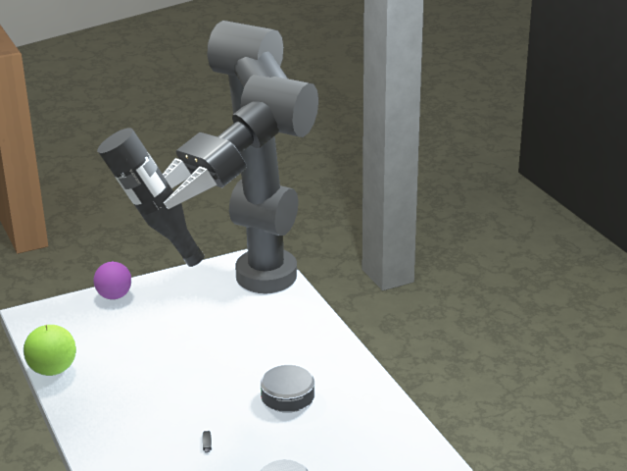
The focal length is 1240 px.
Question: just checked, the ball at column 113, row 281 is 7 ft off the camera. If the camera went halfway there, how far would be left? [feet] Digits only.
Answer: 3.5

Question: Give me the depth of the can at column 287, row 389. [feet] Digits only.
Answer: 6.2

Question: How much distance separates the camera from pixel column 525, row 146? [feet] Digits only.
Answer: 13.1

